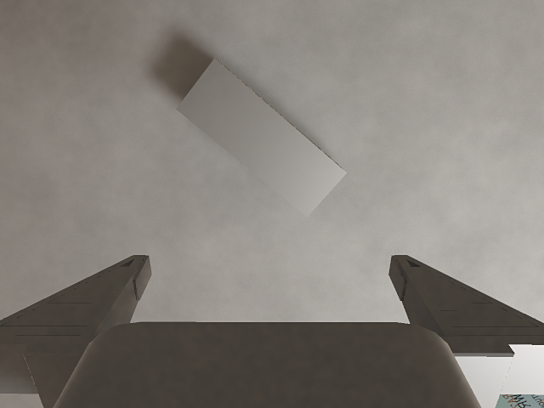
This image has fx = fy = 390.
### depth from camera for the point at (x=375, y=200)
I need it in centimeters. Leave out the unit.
34.2

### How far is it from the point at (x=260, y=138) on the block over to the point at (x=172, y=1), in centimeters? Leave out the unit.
13.4

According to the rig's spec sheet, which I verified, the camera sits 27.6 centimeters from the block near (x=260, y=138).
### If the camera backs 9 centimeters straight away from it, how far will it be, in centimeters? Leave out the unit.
36.6

